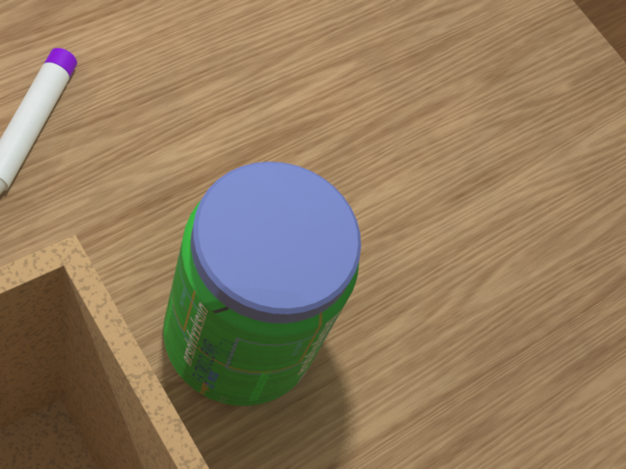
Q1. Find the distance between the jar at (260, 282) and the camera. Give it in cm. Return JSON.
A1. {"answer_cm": 51.1}

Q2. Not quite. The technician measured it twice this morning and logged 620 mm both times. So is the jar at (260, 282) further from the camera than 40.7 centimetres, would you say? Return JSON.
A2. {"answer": true}

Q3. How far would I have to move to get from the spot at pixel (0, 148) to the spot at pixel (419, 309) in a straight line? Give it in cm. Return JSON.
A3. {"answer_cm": 31.1}

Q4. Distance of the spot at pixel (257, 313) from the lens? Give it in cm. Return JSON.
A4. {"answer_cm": 61.8}

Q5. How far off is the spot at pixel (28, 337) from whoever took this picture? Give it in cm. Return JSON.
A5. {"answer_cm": 60.2}

